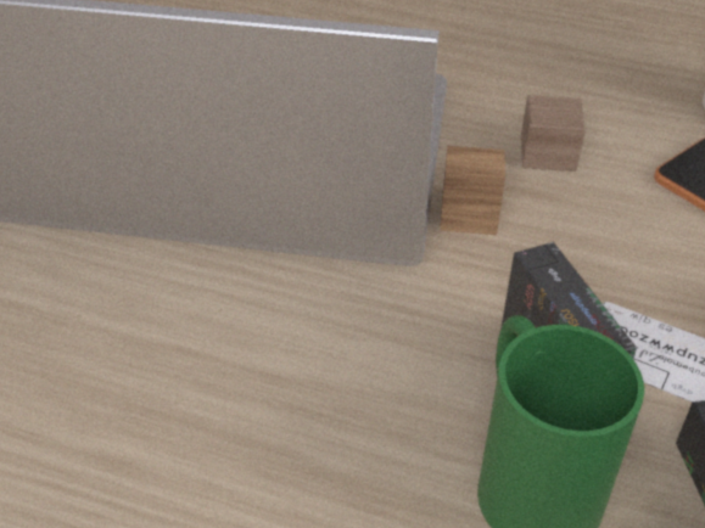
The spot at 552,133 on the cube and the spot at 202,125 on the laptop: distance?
27.7 centimetres
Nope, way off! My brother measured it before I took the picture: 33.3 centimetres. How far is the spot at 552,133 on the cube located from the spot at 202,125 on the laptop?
33.3 centimetres
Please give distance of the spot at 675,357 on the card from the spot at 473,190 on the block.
20.4 centimetres
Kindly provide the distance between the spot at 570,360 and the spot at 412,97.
19.3 centimetres
